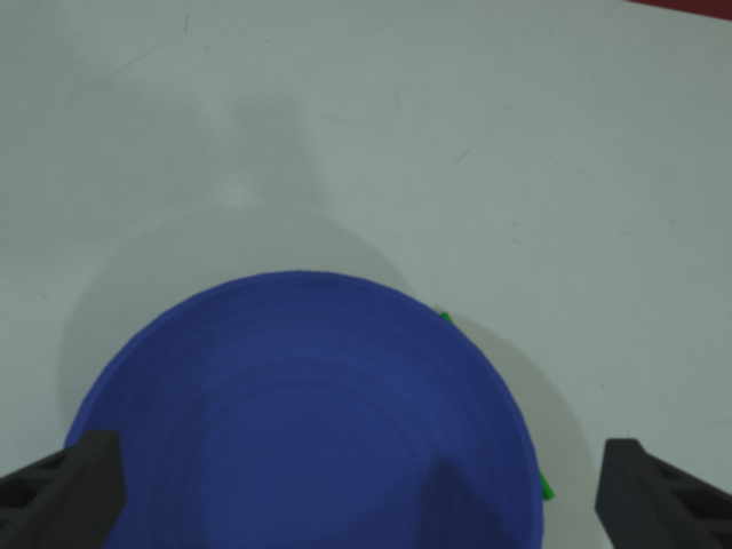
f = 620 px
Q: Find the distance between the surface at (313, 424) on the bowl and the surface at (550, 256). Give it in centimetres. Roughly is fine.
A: 12 cm
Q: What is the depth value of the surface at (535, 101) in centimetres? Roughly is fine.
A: 31 cm
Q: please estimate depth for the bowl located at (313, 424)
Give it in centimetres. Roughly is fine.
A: 19 cm
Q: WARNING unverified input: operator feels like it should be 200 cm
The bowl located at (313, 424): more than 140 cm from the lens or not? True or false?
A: false
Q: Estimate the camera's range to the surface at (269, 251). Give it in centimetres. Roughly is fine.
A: 23 cm
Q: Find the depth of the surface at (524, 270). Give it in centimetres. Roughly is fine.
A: 25 cm
